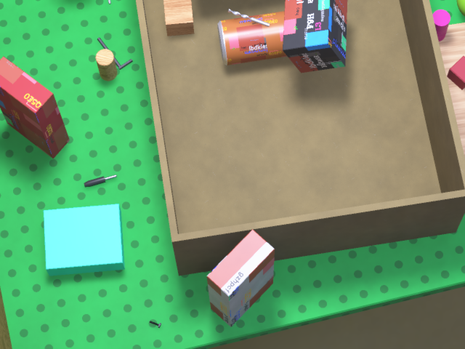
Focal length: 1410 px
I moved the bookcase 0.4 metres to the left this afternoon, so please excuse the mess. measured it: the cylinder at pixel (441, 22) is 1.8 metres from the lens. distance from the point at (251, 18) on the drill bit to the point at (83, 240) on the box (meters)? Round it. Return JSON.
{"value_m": 0.3}

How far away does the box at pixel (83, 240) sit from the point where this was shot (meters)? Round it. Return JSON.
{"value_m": 1.7}

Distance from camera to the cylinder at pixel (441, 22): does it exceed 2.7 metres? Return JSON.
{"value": false}

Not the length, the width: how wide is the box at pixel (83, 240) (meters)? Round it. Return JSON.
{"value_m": 0.1}

